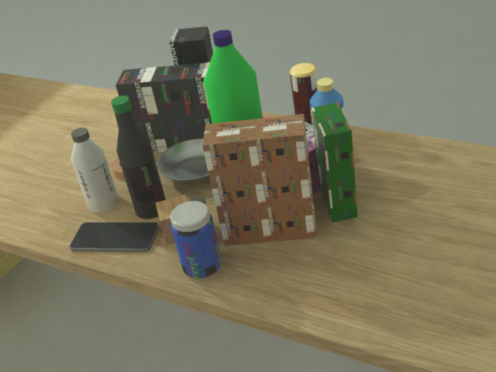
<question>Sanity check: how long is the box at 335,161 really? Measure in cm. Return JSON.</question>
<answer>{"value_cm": 19.7}</answer>
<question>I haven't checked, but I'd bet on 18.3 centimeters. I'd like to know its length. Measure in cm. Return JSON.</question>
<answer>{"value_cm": 19.7}</answer>
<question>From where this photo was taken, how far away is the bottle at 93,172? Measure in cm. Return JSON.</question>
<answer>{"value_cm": 126.1}</answer>
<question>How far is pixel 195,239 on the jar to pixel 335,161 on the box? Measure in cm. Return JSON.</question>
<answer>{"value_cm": 25.4}</answer>
